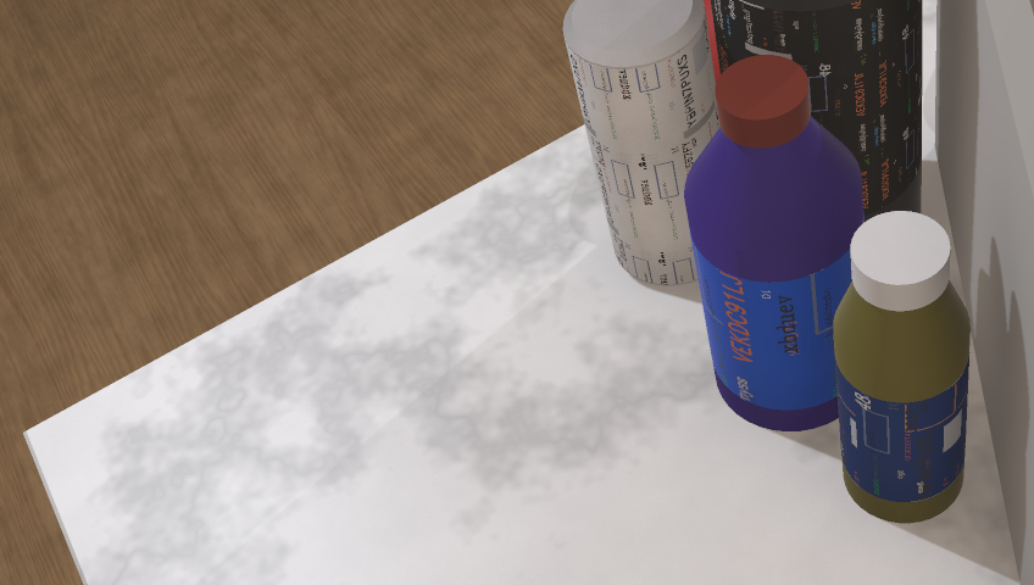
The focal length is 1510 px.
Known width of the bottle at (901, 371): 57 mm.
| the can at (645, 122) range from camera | 758 mm |
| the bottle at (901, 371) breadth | 57 mm |
